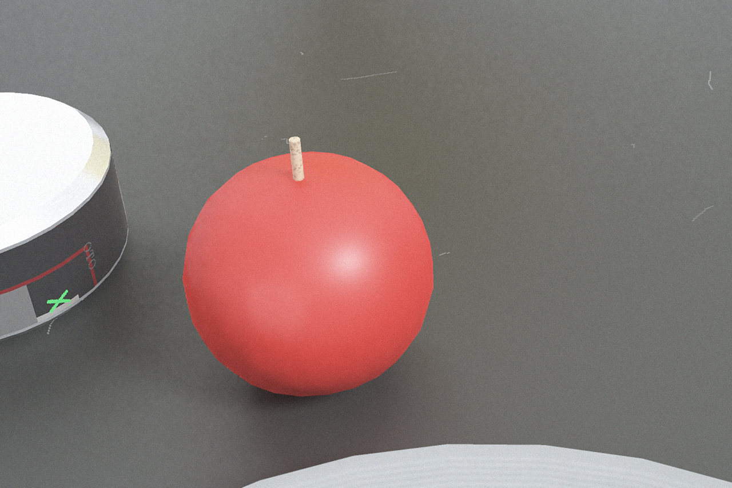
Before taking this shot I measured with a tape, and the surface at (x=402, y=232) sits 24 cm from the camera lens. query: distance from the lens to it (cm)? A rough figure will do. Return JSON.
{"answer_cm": 24}
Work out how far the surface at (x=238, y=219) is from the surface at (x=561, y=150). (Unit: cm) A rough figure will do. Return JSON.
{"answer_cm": 14}
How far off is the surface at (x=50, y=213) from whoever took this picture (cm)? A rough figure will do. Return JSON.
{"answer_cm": 27}
